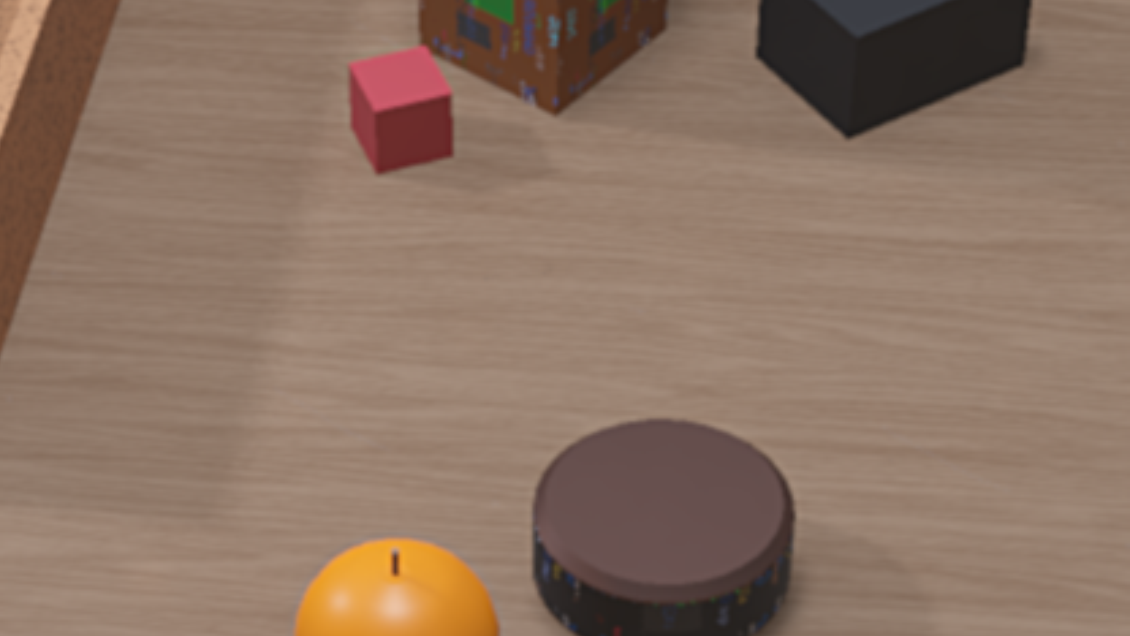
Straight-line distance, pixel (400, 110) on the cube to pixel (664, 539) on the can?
~0.25 m

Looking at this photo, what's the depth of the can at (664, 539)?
~1.24 m

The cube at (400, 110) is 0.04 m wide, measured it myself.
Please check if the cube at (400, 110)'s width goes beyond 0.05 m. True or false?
false

